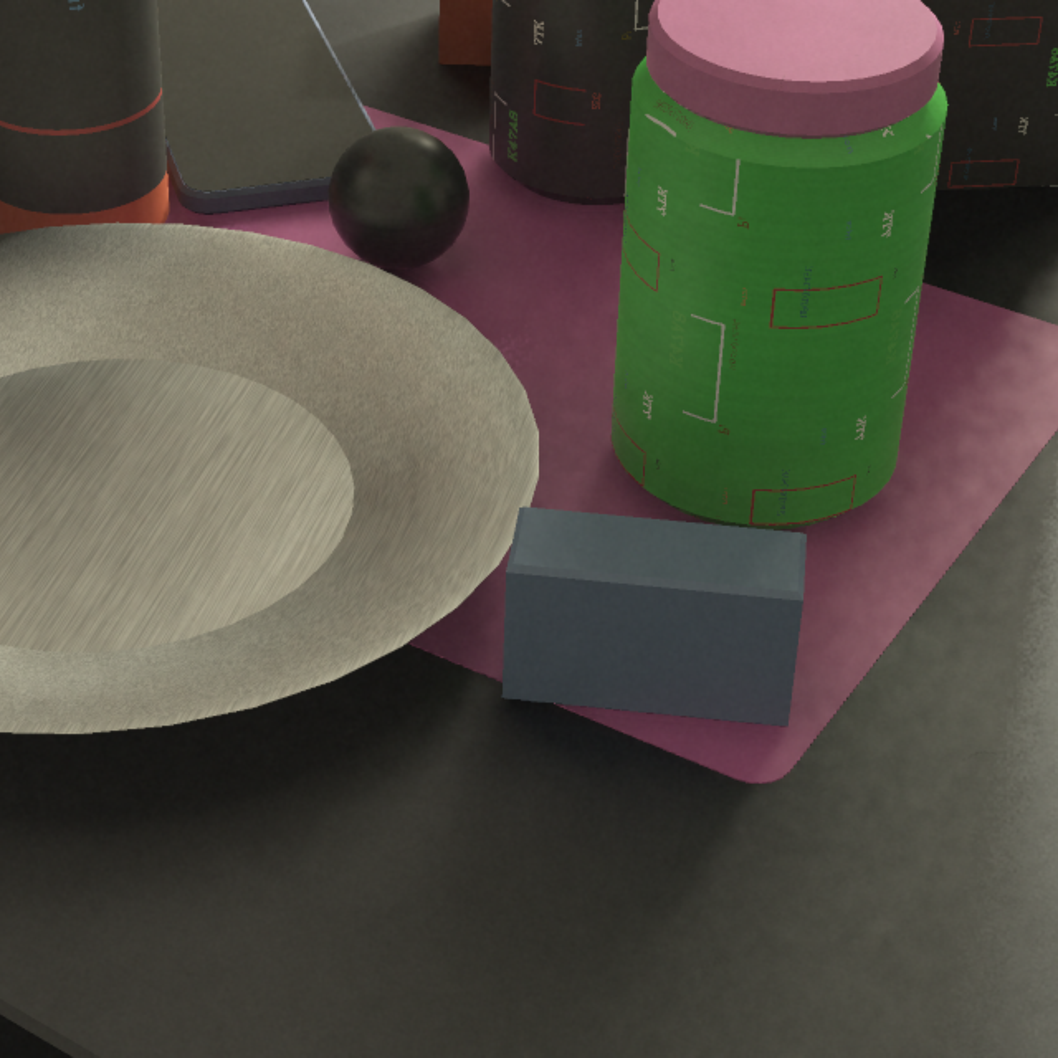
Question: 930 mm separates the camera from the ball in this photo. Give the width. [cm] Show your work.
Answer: Depth = 93.0 cm (from the question)
Endpoints: (328, 197), (468, 197)
Apparent span = 468 − 328 = 140 px
Focal length ≈ 2530 px
True span = depth × apparent span / focal length = 93.0 × 140 / 2530 = 5.1 cm
